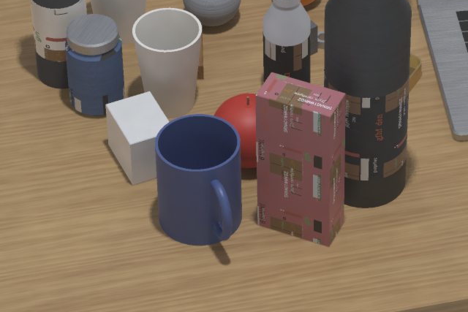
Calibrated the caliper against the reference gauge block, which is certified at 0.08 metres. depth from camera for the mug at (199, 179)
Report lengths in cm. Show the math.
Physical span ≈ 8.6 cm
Edges: (156, 181), (240, 178)
Span in the image = √((240 - 156)² + (181 - 178)²) = 84 px
Focal length ≈ 2380 px
Distance from the camera = focal length · physical span / span in the image = 2380 · 8.6 / 84 = 243.7 cm
